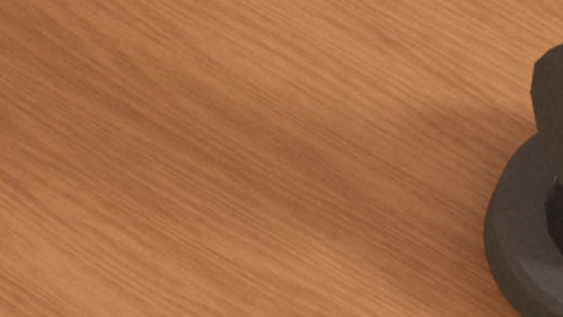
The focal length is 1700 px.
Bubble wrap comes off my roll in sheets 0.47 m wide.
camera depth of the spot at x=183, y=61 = 0.89 m
